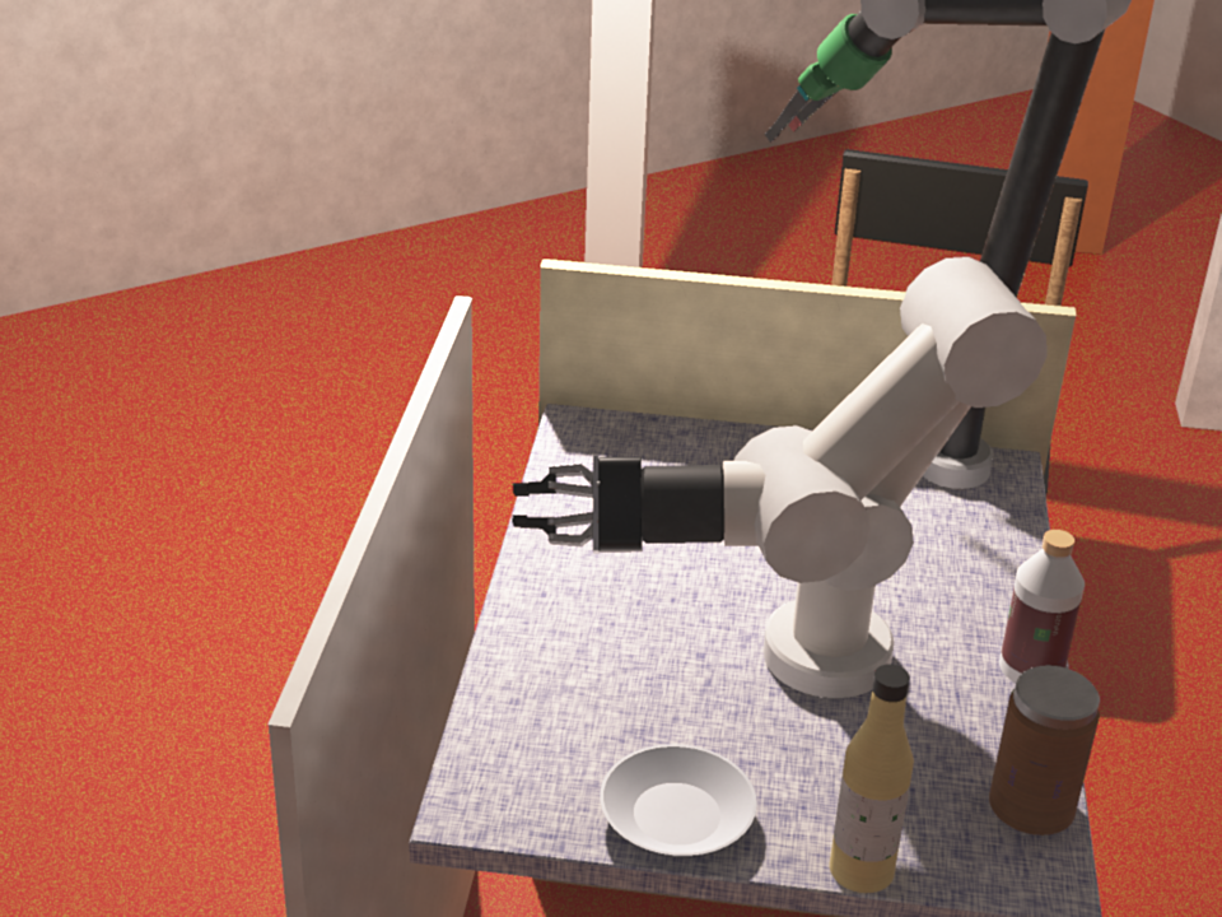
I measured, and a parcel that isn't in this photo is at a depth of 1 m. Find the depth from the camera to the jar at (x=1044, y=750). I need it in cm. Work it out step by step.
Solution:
Actual span ≈ 7.9 cm
Edge pixels: (1001, 739), (1088, 761)
Span in the image = √((1088 - 1001)² + (761 - 739)²) = 90 px
Focal length ≈ 1770 px
Distance from the camera = focal length × actual span / span in the image = 1770 × 7.9 / 90 = 155.4 cm
